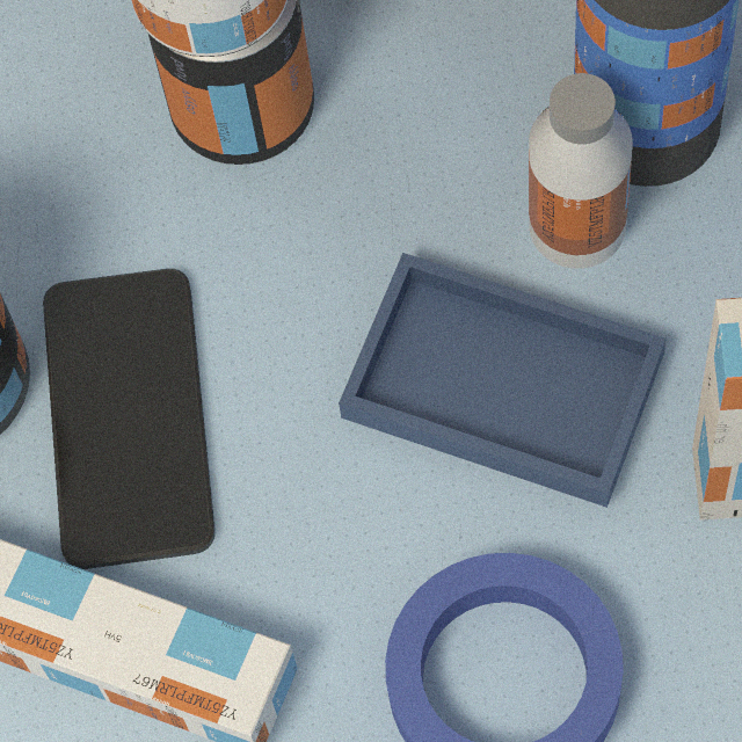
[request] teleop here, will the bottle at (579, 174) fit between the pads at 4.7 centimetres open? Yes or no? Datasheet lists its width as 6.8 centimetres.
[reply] No.
